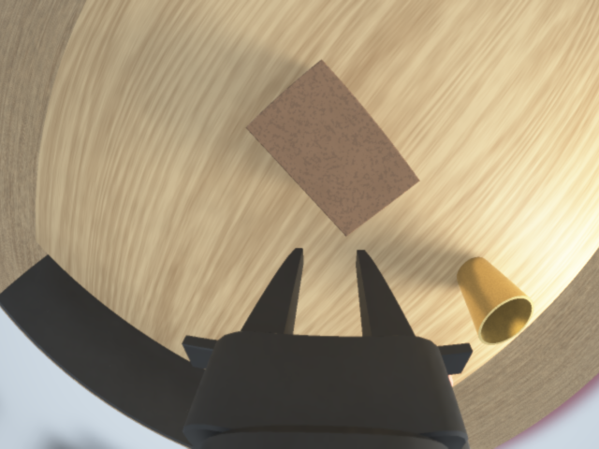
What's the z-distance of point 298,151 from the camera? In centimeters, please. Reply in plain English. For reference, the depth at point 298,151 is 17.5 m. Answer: Roughly 17.5 cm. The 17.5 m figure must have the wrong number or unit.
